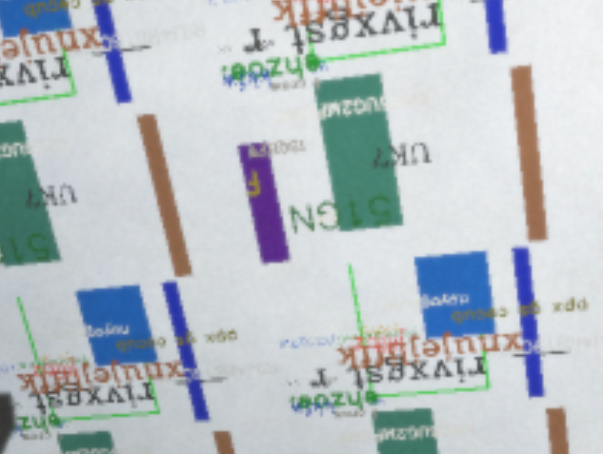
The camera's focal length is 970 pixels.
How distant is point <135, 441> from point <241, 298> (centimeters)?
5.5 cm
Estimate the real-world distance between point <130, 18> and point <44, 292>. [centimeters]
7.6 cm
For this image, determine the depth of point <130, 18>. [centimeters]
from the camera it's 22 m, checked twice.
It looks closer to 22.3 cm, so I'd double-check that 22 m.
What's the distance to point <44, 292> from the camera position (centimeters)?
25.4 cm
